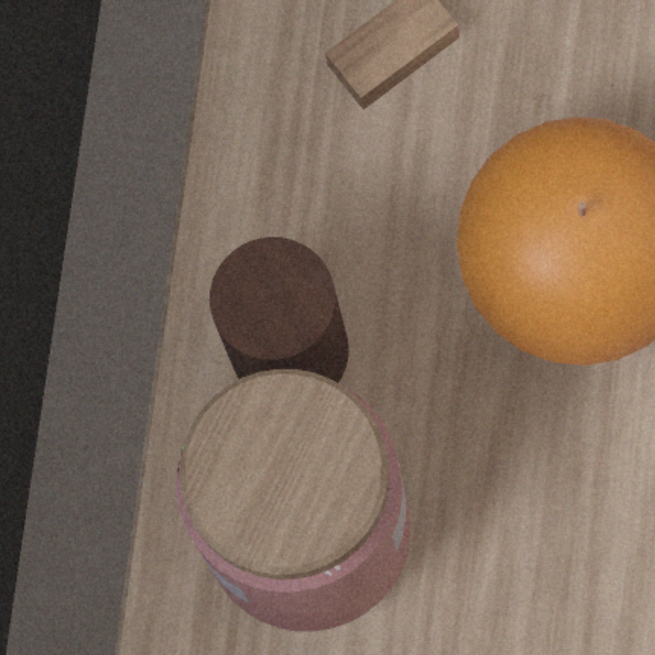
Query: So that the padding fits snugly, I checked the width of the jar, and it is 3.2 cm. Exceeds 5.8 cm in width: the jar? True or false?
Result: false
